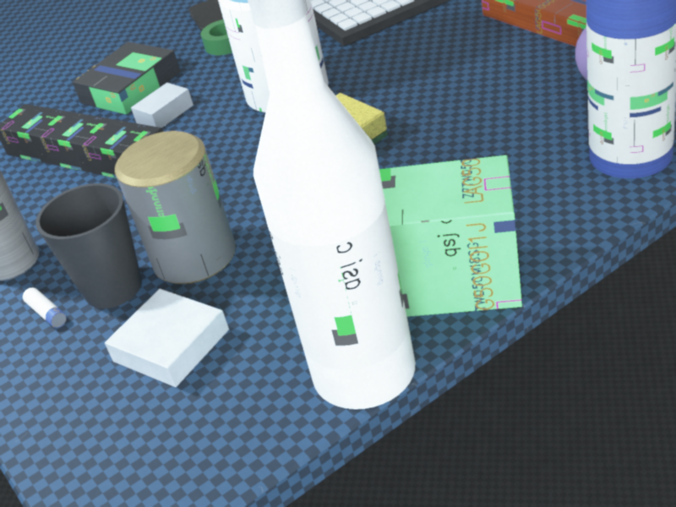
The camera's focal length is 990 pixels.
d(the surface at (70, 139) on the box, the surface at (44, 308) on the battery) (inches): 9
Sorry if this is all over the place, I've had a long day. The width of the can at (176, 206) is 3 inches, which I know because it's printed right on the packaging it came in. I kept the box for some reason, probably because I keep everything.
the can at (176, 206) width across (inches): 3
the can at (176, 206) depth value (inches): 32.7
